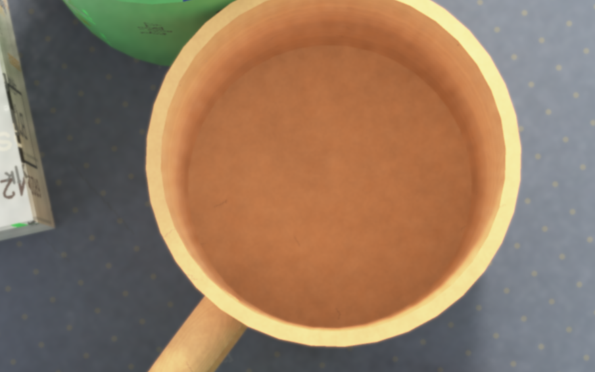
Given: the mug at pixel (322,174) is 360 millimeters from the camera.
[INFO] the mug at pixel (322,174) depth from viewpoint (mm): 360
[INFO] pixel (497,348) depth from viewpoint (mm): 360
